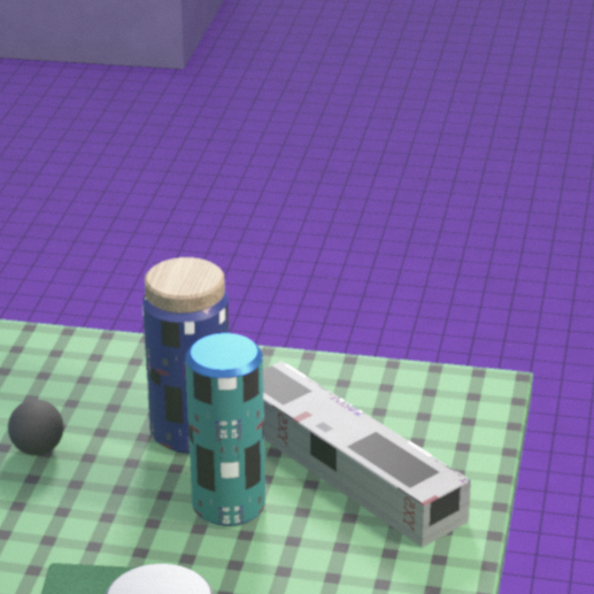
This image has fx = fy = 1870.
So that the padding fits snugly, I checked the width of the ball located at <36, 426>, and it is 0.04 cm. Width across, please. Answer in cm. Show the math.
0.04 cm can't be right, so I'll go by the picture.
Depth ≈ 140.3 cm
Edge pixels: (16, 407), (55, 446)
Size in the image = √((55 − 16)² + (446 − 407)²) = 55 px
Real size = depth × size in the image / focal length = 140.3 × 55 / 1870 = 4.1 cm
